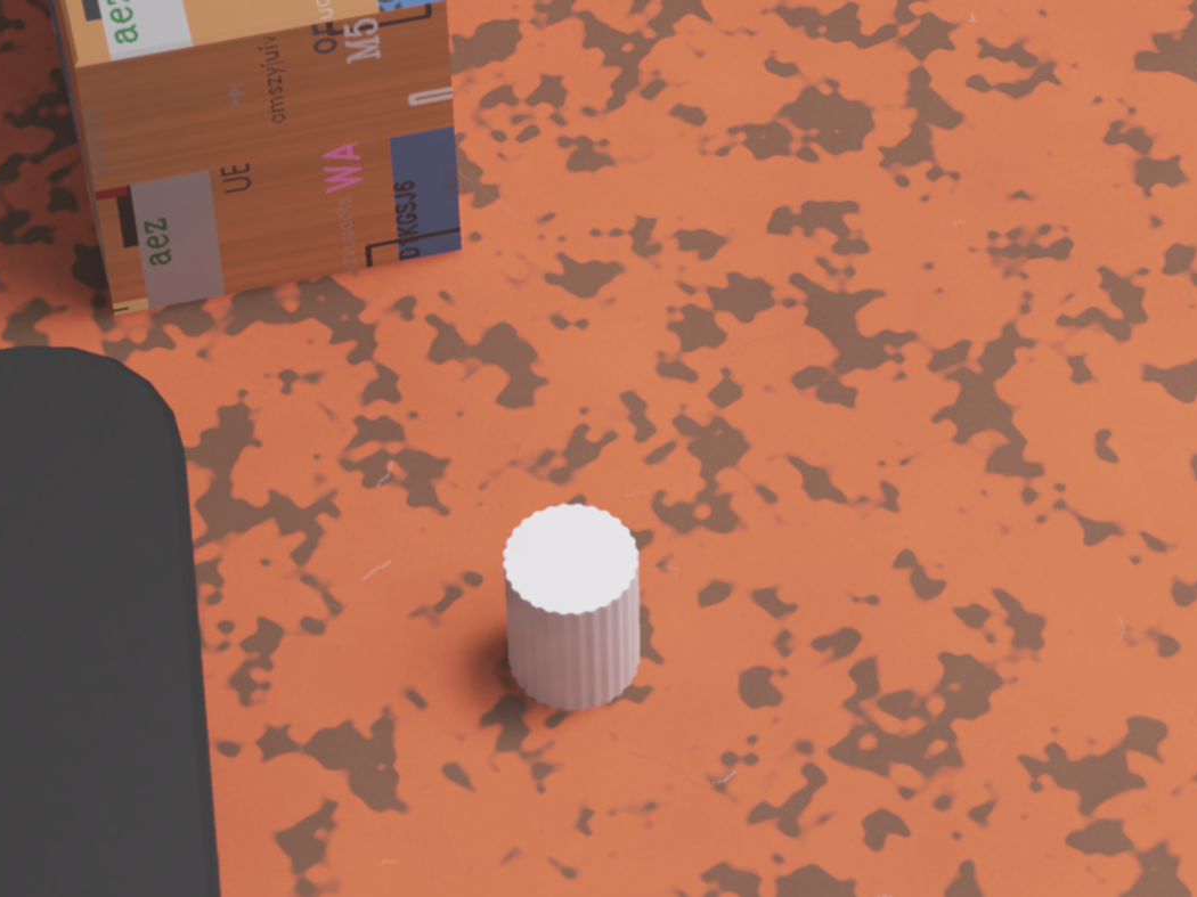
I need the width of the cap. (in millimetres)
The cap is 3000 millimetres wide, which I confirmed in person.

I think there's been a mix-up: it looks like 22 millimetres, not 3000 millimetres.

